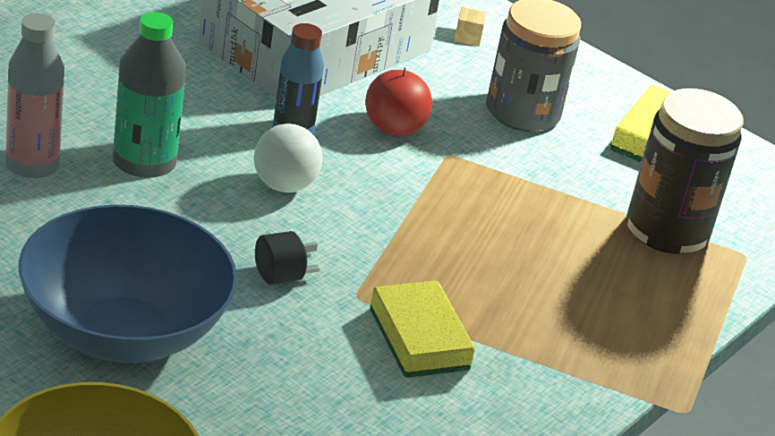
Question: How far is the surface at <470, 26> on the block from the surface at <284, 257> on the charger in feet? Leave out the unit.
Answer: 1.7

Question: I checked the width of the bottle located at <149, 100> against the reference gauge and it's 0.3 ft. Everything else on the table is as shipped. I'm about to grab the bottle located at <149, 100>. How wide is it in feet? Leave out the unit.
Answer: 0.3

